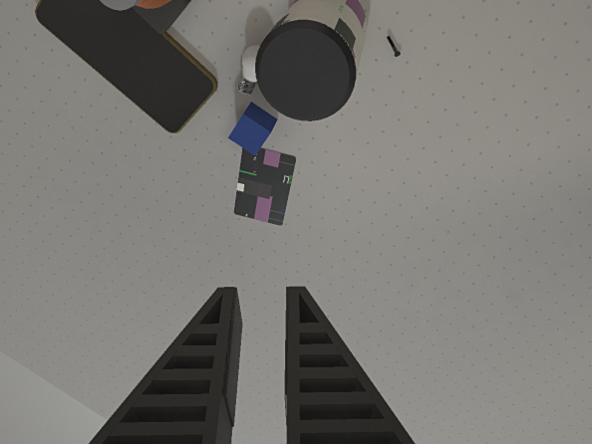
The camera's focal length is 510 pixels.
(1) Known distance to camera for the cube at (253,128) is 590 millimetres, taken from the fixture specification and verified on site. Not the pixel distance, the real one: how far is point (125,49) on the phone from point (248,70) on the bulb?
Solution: 151 millimetres
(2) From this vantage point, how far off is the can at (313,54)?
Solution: 410 millimetres
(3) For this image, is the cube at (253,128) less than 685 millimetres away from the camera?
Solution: yes
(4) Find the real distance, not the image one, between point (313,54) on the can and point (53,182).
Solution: 489 millimetres
